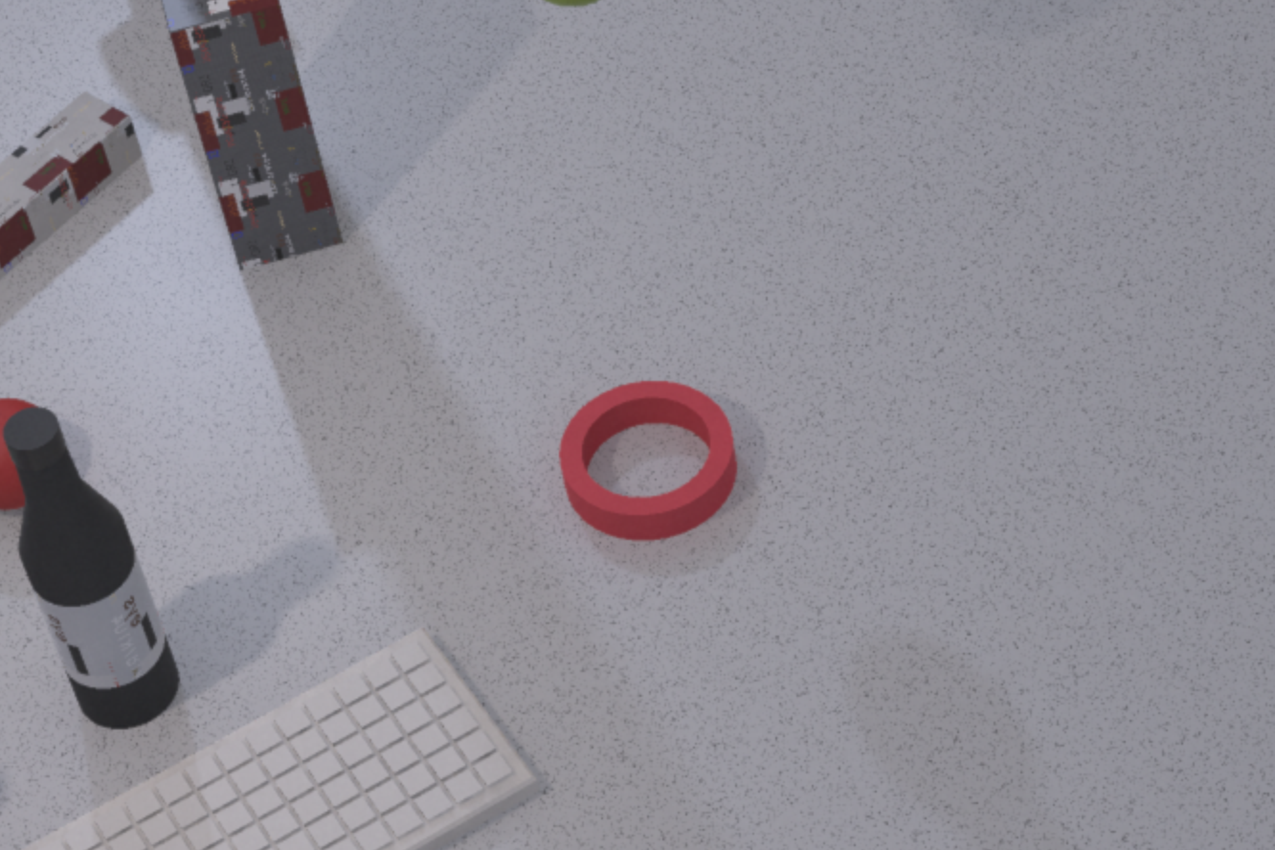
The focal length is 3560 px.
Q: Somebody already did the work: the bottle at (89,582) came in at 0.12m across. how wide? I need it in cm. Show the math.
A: Physical size ≈ 12.0 cm (given)
No estimate is needed, so the answer is 12.0 cm.
